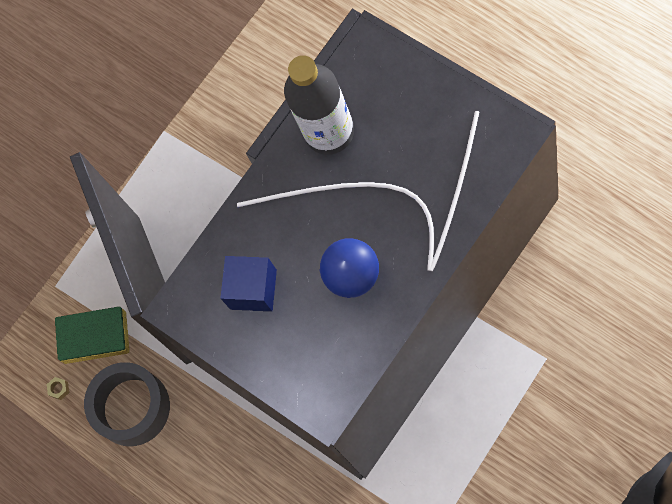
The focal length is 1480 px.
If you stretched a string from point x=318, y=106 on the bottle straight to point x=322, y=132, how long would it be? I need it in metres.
~0.06 m
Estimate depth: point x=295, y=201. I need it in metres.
Depth: 1.73 m.
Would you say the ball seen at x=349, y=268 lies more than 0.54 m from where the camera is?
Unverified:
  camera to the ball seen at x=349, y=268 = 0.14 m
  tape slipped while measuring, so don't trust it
yes
